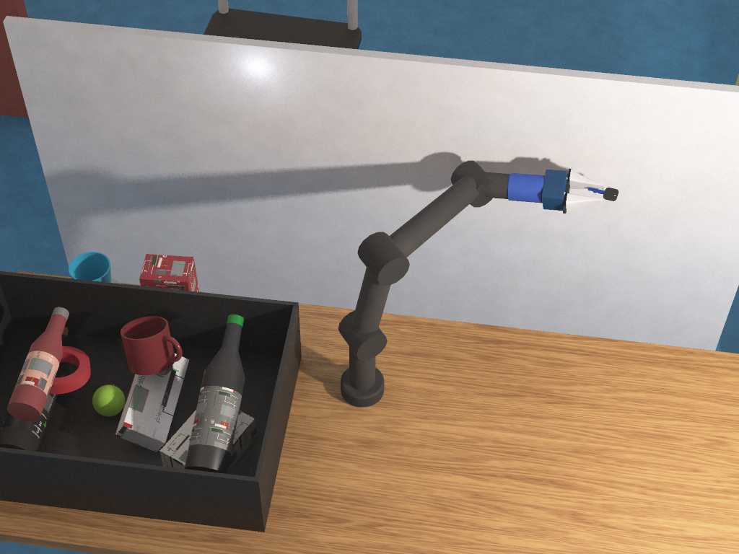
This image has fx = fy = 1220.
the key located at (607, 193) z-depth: 7.7 feet.
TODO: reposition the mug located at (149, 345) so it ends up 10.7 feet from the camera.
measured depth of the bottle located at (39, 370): 7.2 feet.
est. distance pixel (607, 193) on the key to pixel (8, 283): 3.9 feet.
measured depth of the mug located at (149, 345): 7.4 feet.
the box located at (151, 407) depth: 7.5 feet.
